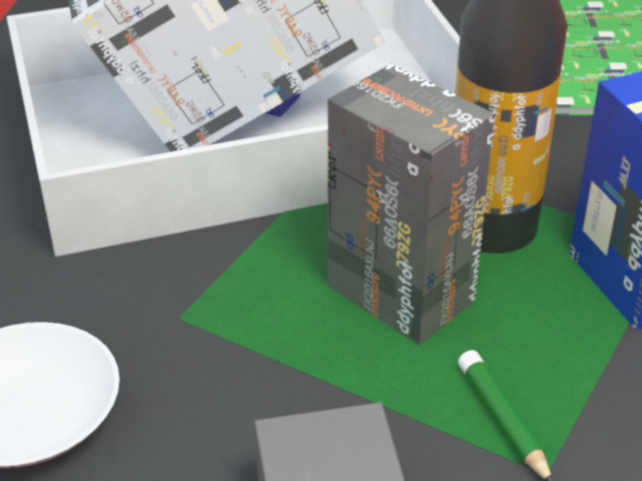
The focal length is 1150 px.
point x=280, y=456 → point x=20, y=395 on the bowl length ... 214 millimetres
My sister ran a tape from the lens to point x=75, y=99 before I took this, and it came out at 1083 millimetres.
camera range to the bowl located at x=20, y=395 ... 797 millimetres
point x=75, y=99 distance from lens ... 1083 millimetres
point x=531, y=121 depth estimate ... 835 millimetres
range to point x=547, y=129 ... 853 millimetres
